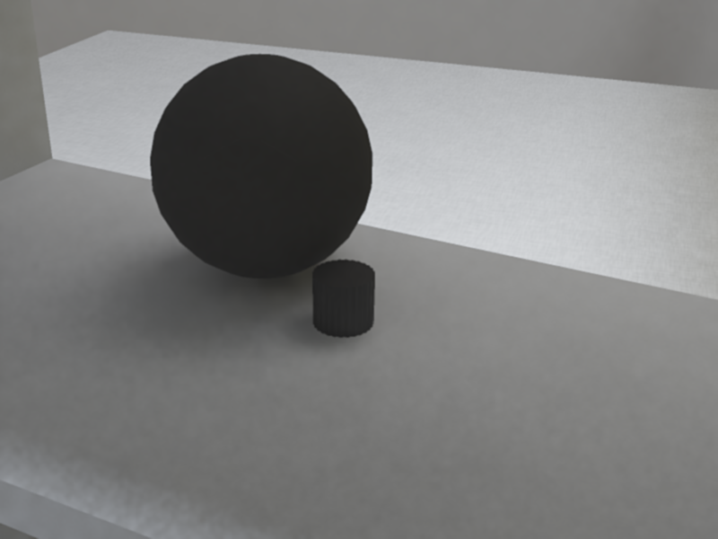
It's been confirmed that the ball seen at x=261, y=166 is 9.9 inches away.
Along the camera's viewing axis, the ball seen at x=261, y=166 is 9.9 inches out.
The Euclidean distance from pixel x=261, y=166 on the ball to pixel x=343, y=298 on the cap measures 1.6 inches.
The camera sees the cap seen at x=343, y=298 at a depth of 10.1 inches.
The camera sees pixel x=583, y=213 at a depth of 36.6 inches.
